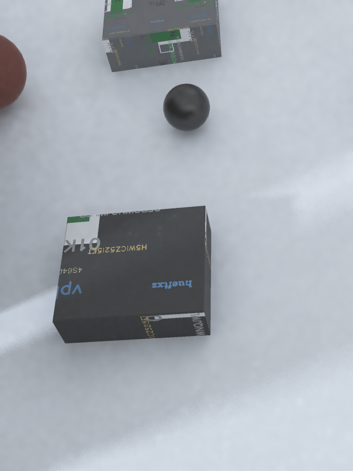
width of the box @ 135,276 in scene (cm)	8.7
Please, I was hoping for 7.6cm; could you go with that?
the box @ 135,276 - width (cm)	8.7
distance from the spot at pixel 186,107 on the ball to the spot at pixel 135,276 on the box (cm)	13.2
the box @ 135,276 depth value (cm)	43.6
